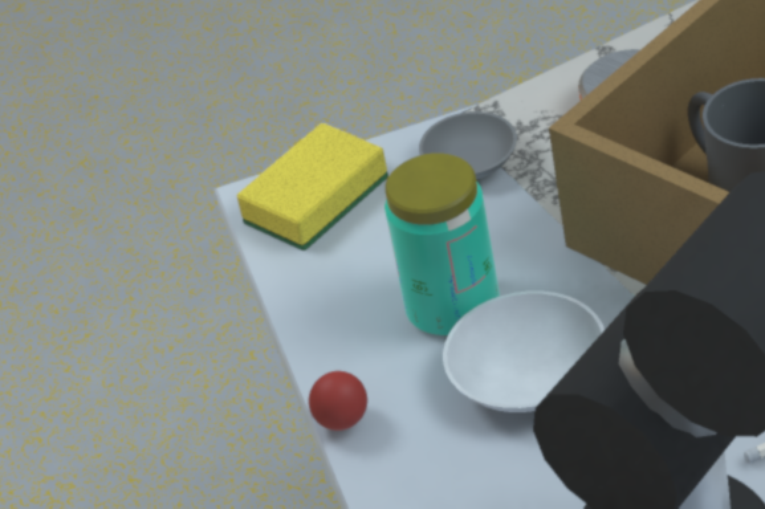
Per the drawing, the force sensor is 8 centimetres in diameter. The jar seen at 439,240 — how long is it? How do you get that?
Distance ≈ 178.3 cm
Opposite edges: (424, 154), (457, 320)
Size in the image = sqrt((457 - 424)^2 + (320 - 154)^2) = 169 px
Focal length ≈ 2410 px
Real size = distance * size in the image / focal length = 178.3 * 169 / 2410 = 12.5 cm
